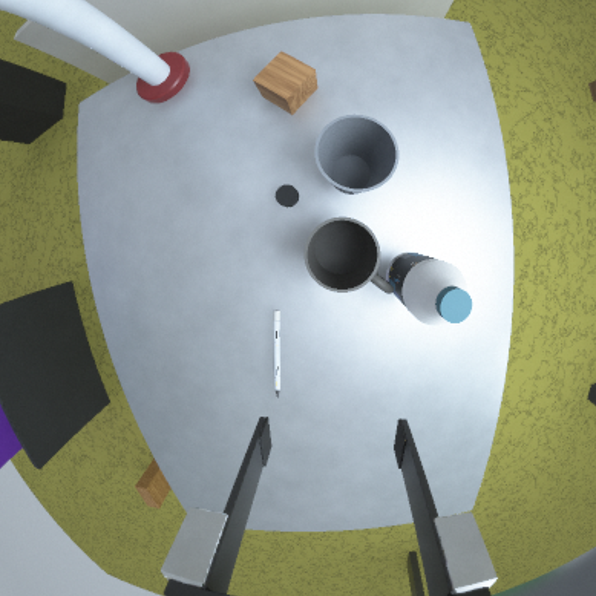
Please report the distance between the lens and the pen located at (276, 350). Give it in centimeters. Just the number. 41.1
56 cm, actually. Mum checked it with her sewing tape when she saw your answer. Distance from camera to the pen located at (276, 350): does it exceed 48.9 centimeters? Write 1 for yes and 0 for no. 1
